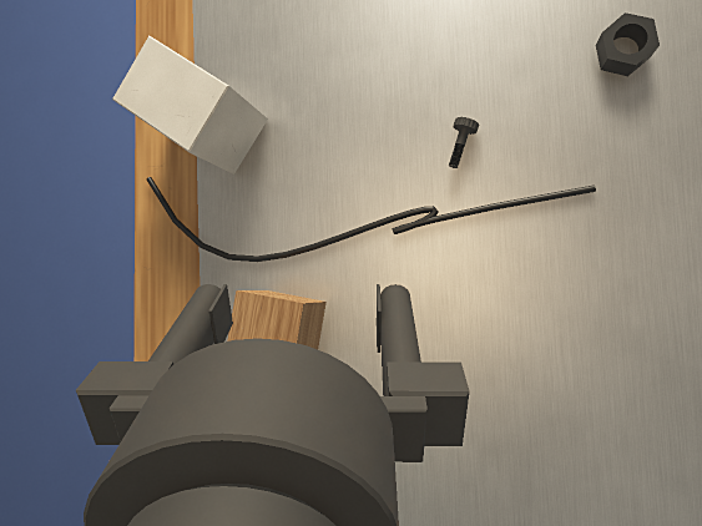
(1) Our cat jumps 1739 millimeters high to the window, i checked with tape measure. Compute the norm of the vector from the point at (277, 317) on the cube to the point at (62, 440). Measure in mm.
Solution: 1196 millimeters
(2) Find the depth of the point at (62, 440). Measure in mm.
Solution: 1155 millimeters
